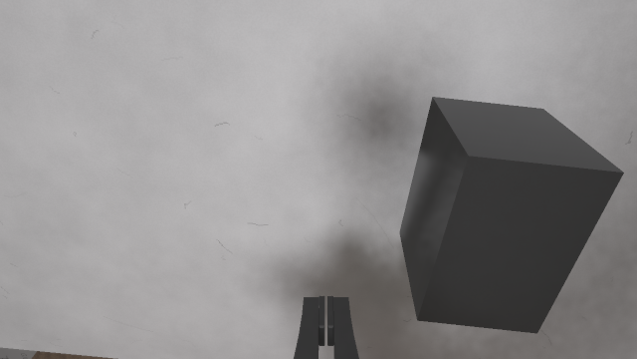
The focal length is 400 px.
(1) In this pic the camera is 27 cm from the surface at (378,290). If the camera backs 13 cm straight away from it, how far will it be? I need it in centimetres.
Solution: Going by the figure you gave, it's 40 cm.
